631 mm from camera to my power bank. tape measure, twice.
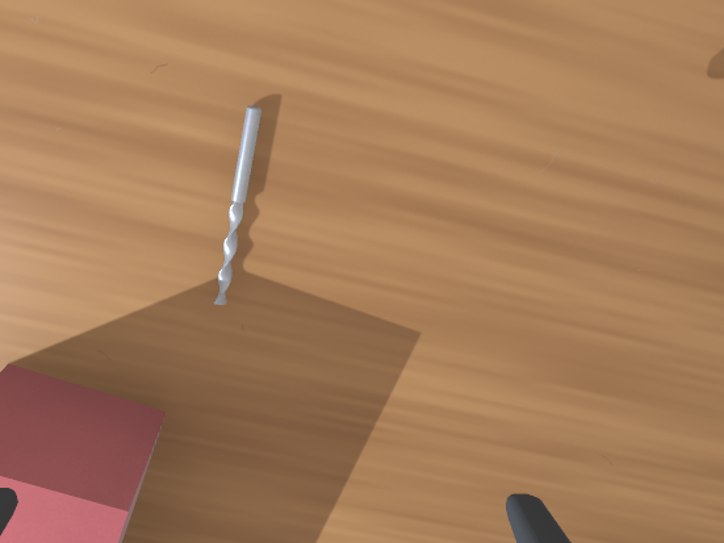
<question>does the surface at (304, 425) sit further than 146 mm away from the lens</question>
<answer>Yes</answer>
